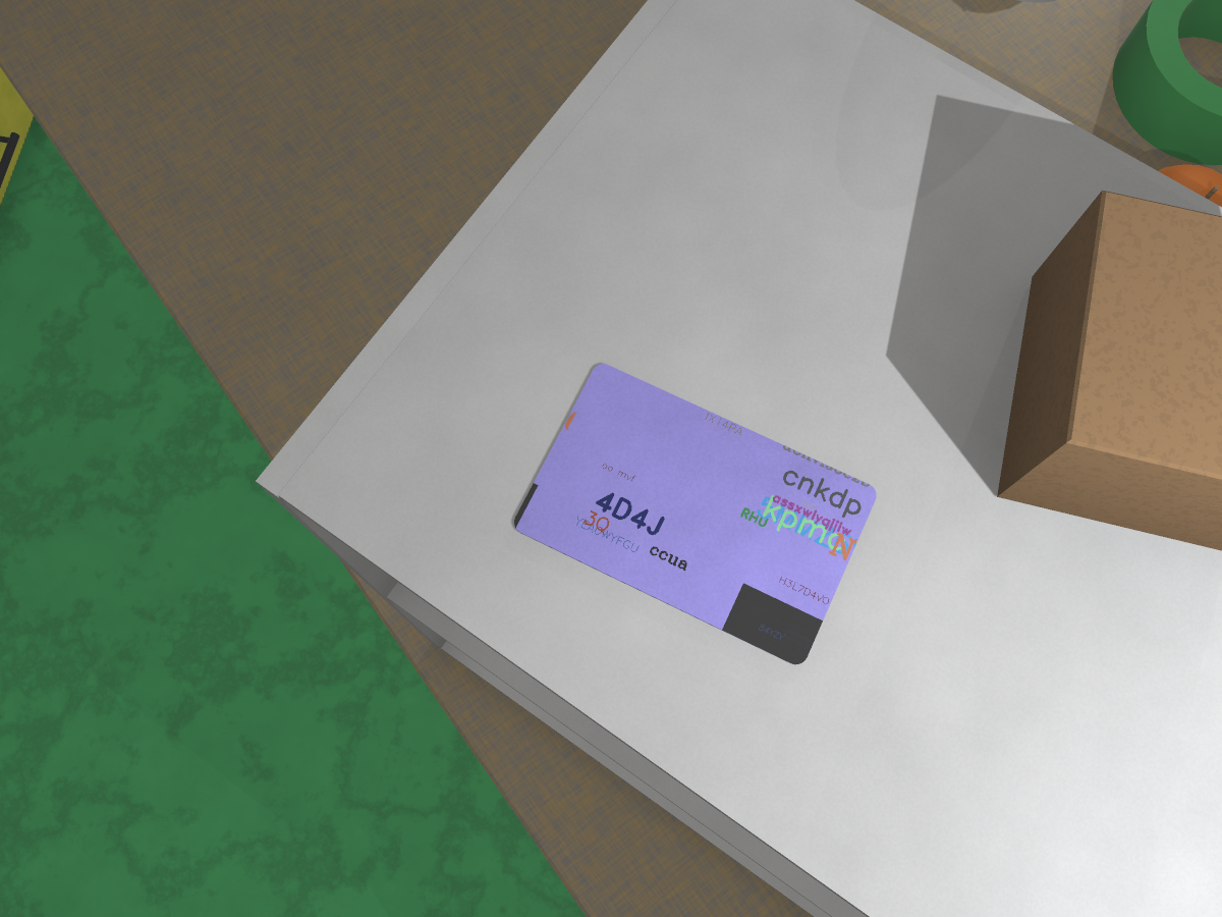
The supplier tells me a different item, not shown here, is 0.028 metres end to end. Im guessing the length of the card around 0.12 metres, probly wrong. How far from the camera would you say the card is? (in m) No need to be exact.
0.31 metres
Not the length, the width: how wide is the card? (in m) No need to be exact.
0.05 metres
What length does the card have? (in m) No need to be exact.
0.09 metres
